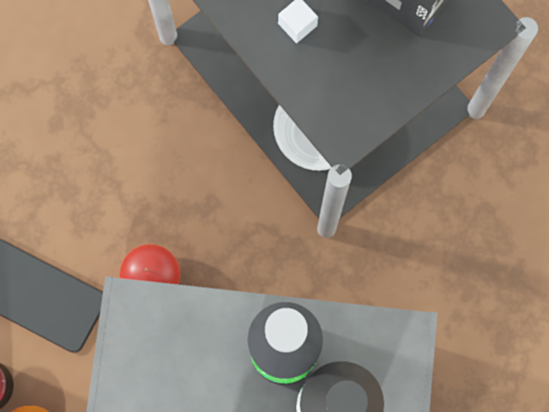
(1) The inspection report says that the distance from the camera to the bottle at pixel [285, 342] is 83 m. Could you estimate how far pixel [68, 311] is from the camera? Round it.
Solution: approximately 133 cm
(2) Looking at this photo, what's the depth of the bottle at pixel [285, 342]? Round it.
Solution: It looks closer to 83 cm, so I'd double-check that 83 m.
